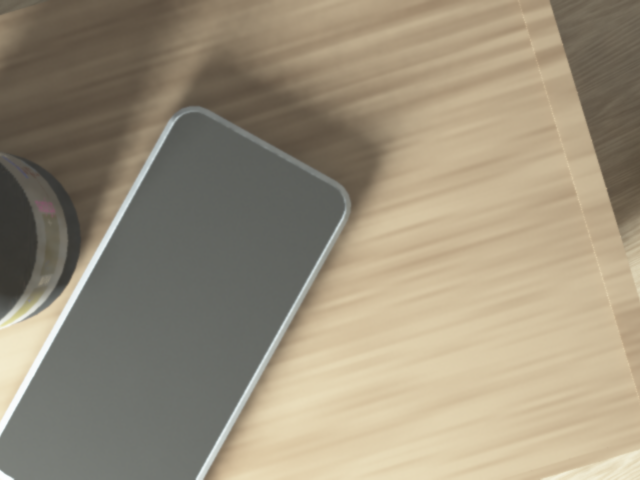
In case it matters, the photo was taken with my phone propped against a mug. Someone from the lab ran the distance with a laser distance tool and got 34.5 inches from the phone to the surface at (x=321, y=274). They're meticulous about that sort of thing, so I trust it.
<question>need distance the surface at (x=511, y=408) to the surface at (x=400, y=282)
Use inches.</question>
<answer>2.7 inches</answer>
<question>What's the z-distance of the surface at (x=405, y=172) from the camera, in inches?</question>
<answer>34.5 inches</answer>
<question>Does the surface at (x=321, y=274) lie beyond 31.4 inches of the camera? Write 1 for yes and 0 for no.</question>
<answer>1</answer>
